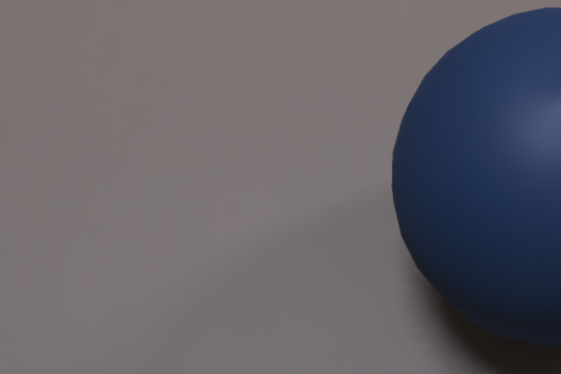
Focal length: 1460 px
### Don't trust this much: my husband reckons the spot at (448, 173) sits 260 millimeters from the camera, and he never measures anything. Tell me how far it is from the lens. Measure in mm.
264 millimeters

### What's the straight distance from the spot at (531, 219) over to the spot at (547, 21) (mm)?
40 millimeters

